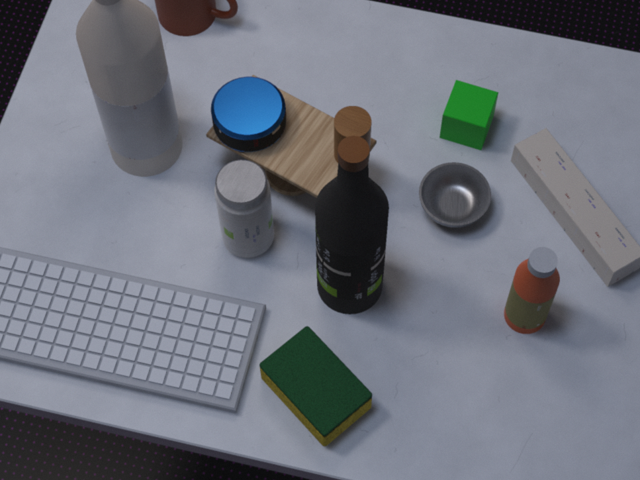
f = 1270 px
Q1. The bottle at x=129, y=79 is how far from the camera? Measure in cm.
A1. 136

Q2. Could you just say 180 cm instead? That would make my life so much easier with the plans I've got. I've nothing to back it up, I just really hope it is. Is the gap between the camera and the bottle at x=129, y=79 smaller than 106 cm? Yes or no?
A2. no

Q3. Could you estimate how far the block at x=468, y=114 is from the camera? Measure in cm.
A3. 151

